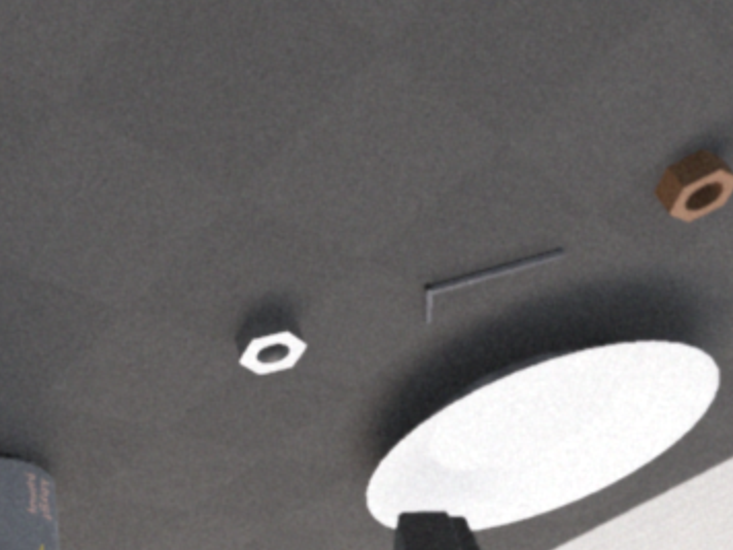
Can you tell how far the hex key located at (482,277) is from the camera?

Around 274mm.

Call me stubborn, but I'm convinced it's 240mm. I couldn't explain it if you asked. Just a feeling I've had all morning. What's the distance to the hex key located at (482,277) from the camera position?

Around 274mm.

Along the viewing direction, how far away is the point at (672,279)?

Around 318mm.

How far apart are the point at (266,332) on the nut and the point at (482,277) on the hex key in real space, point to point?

Around 76mm.

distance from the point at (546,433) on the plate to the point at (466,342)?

Around 104mm.

